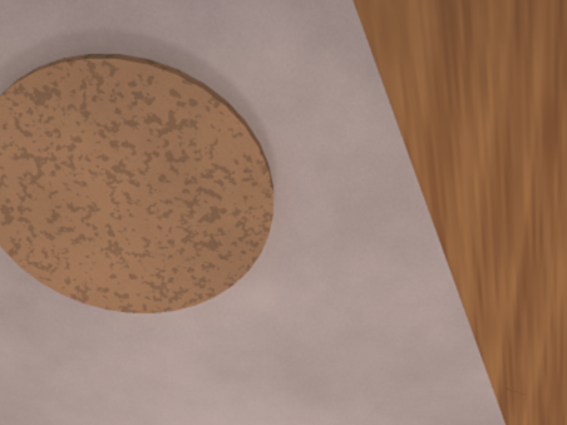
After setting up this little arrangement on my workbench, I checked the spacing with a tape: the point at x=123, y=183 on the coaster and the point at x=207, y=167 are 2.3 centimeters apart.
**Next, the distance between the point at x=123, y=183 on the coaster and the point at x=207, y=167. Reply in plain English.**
The direct distance between the point at x=123, y=183 on the coaster and the point at x=207, y=167 works out to 2.3 centimeters.

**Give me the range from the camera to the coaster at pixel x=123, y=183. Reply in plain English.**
The depth of the coaster at pixel x=123, y=183 is 19.4 centimeters.

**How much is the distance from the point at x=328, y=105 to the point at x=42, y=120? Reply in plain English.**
In the real scene, the point at x=328, y=105 and the point at x=42, y=120 are separated by 7.1 centimeters, point to point.

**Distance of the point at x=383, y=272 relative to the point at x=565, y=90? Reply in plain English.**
In the real scene, the point at x=565, y=90 and the point at x=383, y=272 are separated by 6.9 centimeters, point to point.

